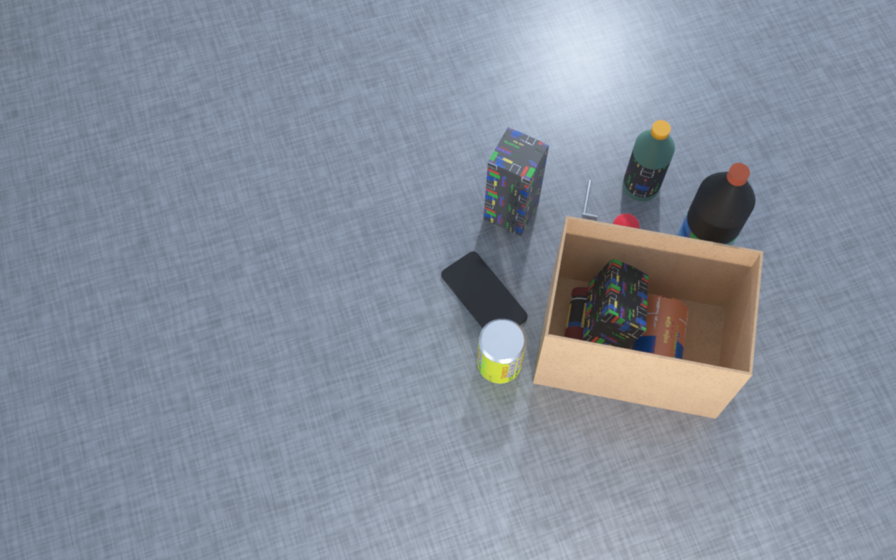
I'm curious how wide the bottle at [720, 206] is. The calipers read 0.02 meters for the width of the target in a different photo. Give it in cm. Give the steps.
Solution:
Depth ≈ 160.9 cm
Edges: (696, 193), (748, 217)
Apparent size = √((748 − 696)² + (217 − 193)²) = 57 px
Focal length ≈ 1060 px
True size = depth × apparent size / focal length = 160.9 × 57 / 1060 = 8.7 cm
